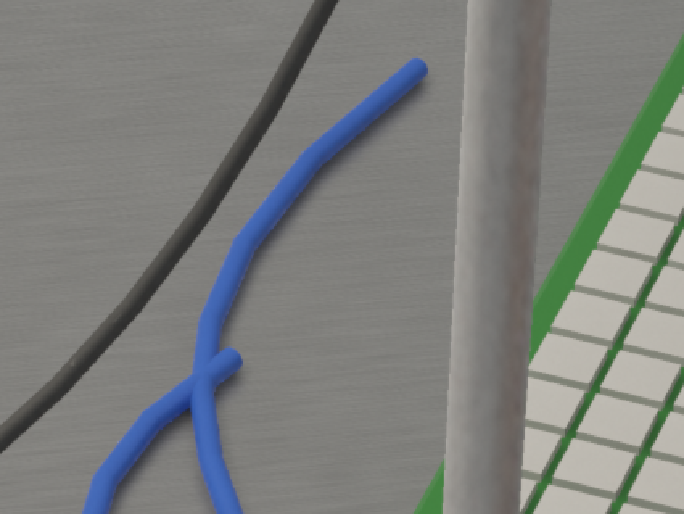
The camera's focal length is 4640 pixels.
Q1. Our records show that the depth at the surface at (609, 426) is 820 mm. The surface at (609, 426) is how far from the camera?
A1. 820 mm

